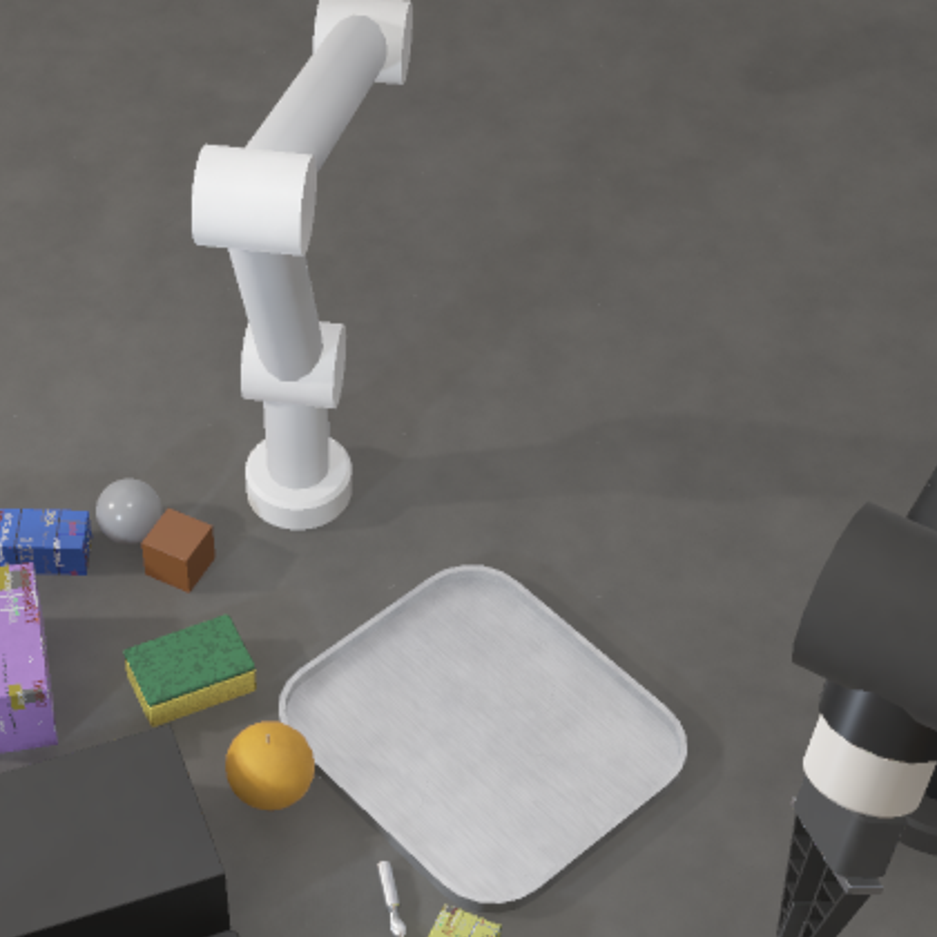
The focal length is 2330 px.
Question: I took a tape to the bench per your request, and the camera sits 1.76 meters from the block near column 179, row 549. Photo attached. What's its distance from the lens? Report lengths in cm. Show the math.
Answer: Depth = 176.0 cm (as stated)
There's nothing to calculate: the depth is 176.0 cm.
